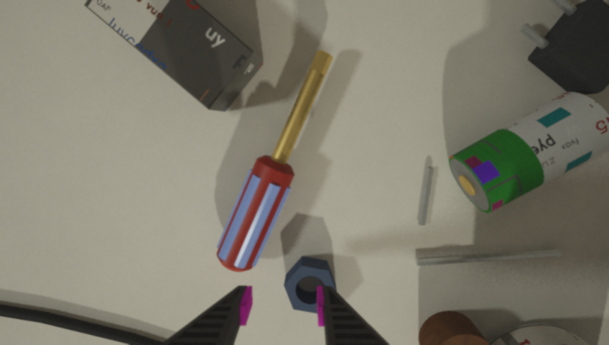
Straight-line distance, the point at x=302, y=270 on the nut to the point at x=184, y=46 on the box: 12.4 centimeters.
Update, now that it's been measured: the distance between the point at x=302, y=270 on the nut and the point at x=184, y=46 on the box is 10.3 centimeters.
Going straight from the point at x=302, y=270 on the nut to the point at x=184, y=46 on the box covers 10.3 centimeters.
